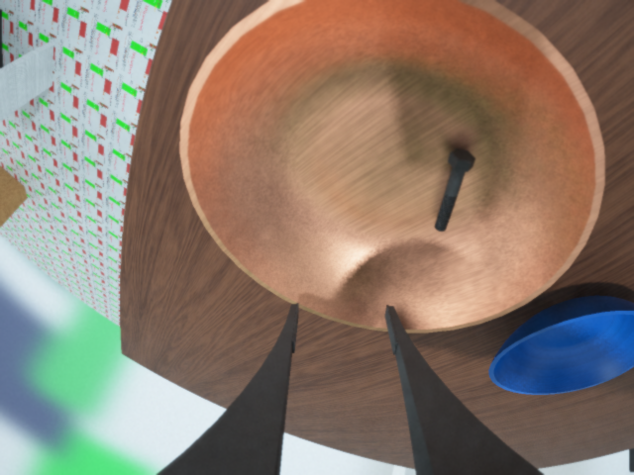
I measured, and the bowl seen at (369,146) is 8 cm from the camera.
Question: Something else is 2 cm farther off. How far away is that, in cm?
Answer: 10 cm.

